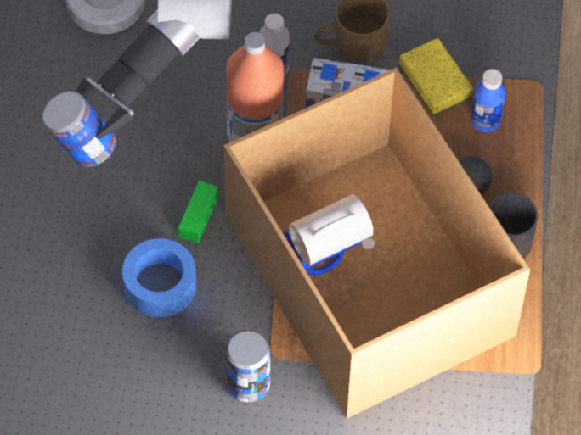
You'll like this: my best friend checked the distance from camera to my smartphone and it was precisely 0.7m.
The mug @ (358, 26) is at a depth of 4.17m.
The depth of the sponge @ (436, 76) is 4.09m.
